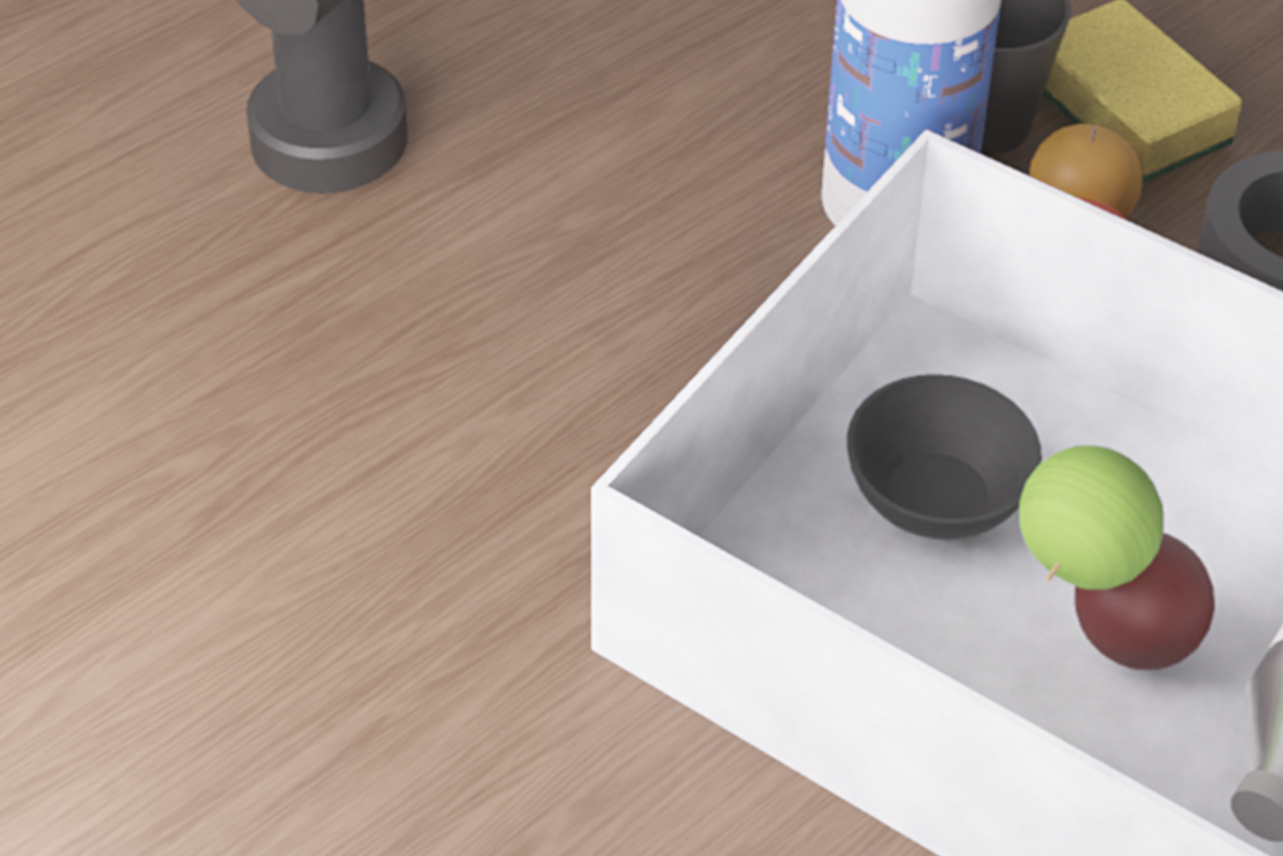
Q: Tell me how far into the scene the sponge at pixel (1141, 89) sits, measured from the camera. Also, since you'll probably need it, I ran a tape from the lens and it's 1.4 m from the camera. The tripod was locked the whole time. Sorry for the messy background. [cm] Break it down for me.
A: Distance = 140.0 cm (as stated)
No estimate is needed, so the answer is 140.0 cm.
